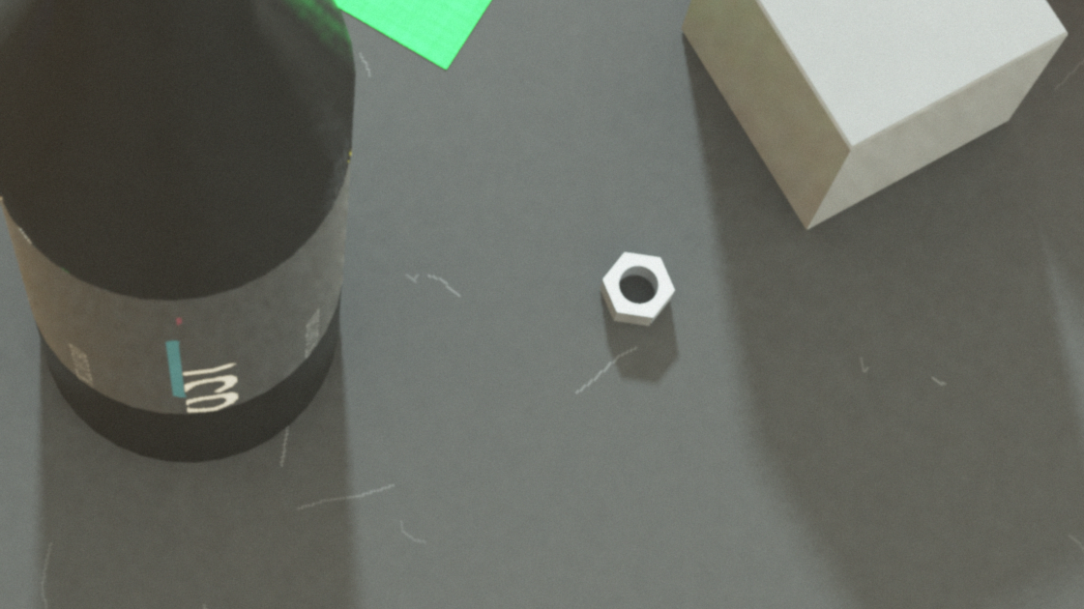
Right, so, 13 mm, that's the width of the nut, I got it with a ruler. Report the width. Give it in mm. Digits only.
13
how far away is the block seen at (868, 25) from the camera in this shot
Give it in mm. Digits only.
569
